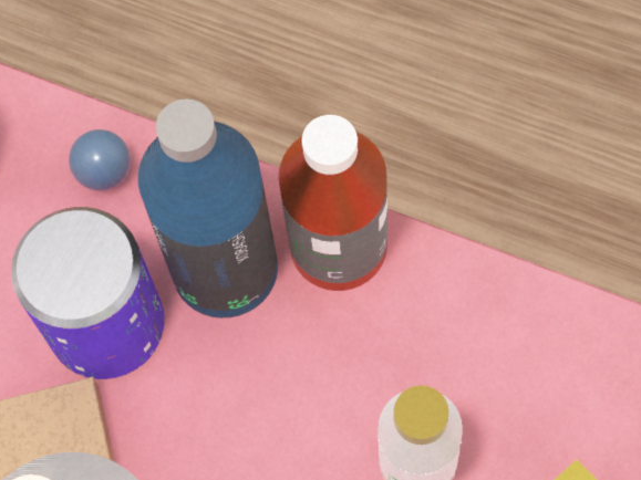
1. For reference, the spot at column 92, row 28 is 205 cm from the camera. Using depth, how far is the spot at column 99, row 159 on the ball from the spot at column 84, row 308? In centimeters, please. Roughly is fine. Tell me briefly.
14 cm
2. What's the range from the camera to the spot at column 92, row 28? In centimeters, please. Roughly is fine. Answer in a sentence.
The answer is 205 cm.
